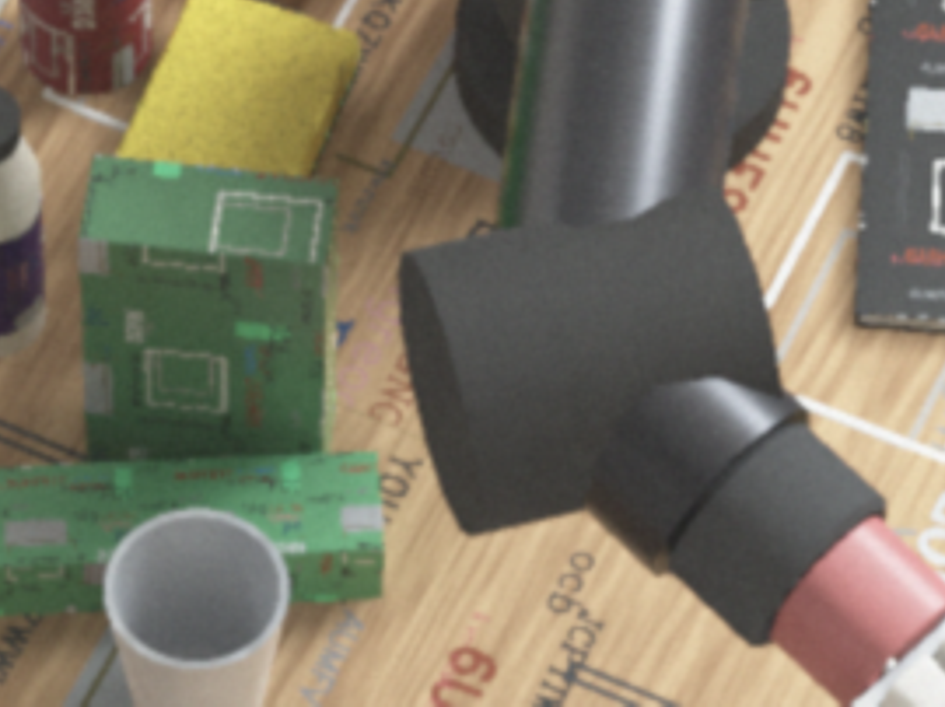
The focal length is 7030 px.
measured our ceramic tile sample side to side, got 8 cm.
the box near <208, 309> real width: 10 cm
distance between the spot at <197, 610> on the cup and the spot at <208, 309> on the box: 12 cm
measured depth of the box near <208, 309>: 261 cm
